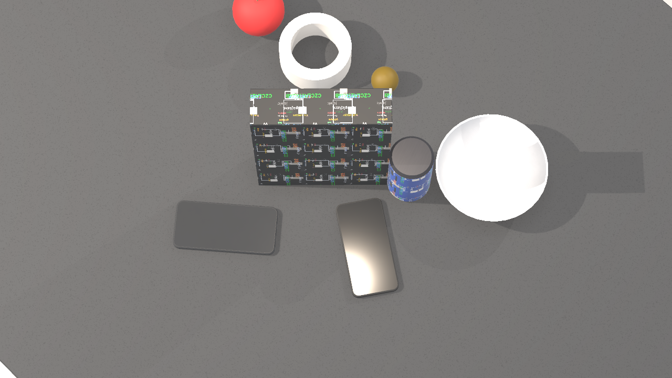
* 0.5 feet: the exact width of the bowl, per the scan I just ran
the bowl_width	0.5 feet
